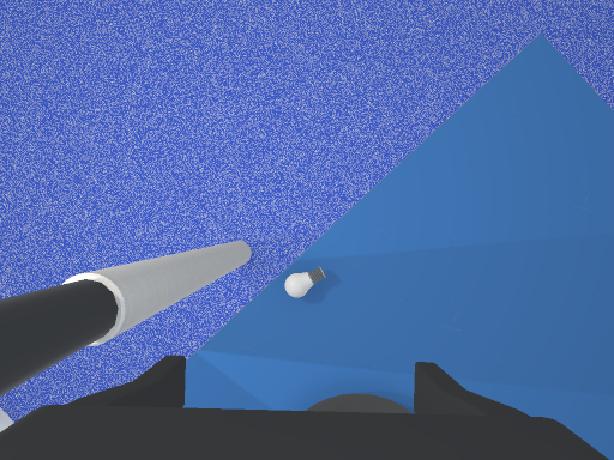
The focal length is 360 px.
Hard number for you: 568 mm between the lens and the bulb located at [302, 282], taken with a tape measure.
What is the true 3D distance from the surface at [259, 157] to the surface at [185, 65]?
577 mm
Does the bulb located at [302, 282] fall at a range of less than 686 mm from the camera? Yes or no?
Yes
